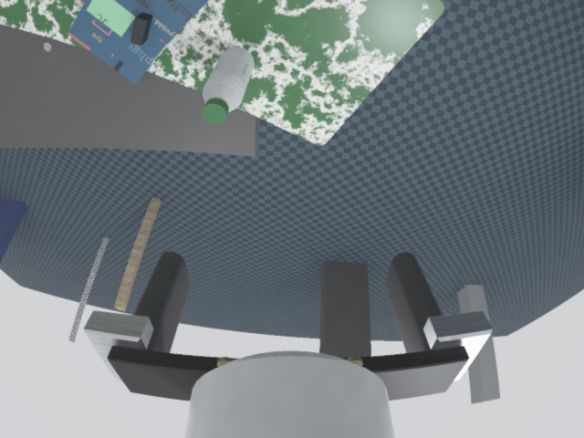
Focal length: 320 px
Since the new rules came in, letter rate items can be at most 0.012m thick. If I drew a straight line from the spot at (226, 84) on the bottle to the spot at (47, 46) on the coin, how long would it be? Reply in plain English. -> The distance is about 0.371m.
